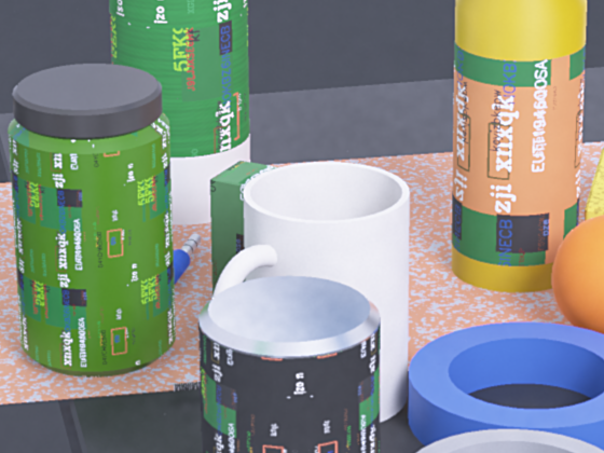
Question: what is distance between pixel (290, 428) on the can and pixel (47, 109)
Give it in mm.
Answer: 240

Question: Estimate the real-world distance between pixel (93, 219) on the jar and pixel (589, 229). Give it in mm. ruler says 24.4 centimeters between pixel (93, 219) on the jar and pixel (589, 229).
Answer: 244

